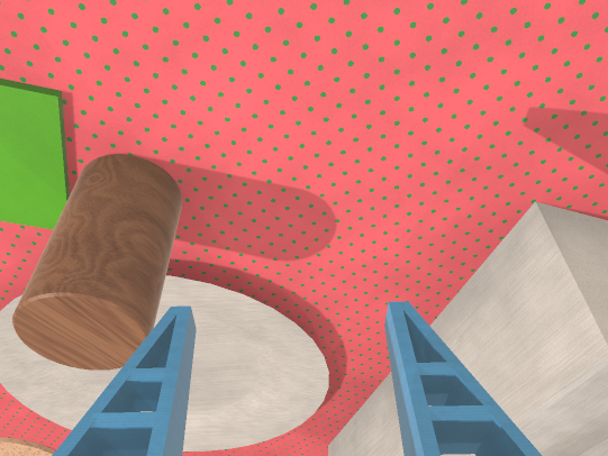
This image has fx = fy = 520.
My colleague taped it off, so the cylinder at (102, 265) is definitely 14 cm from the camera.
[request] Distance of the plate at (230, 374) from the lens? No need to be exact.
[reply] 27 cm
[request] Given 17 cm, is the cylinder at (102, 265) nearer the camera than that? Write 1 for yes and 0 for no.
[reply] 1
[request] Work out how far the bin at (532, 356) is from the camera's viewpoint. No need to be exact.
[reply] 18 cm
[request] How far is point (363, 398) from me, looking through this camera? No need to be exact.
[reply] 29 cm
